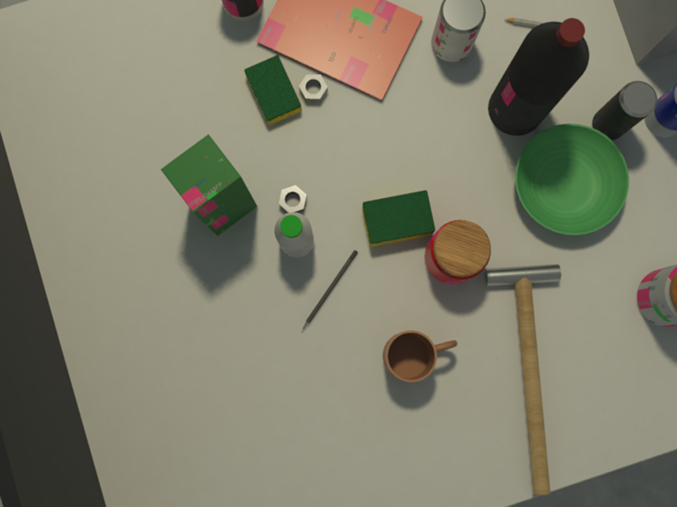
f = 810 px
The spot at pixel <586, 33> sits 128.8 centimeters from the camera.
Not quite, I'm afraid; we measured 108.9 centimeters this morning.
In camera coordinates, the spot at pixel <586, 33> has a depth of 108.9 centimeters.
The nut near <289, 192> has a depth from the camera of 104.6 centimeters.
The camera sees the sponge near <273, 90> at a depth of 105.4 centimeters.
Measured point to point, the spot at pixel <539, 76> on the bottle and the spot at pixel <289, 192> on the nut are 34.7 centimeters apart.
